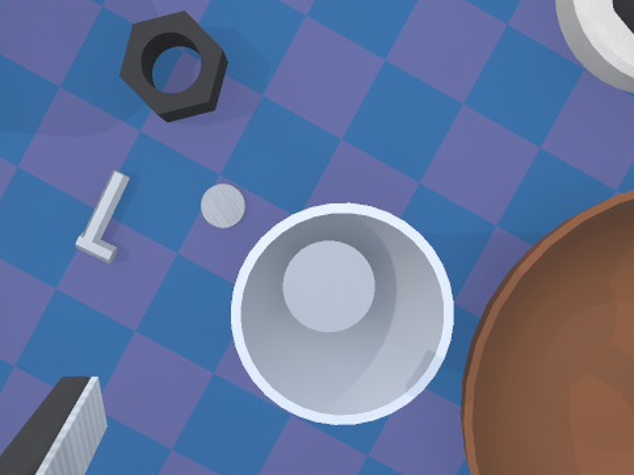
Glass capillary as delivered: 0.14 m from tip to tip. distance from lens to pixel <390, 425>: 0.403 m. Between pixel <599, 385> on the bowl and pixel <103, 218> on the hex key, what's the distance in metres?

0.328 m

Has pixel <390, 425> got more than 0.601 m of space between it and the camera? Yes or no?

no

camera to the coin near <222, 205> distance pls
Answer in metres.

0.395 m

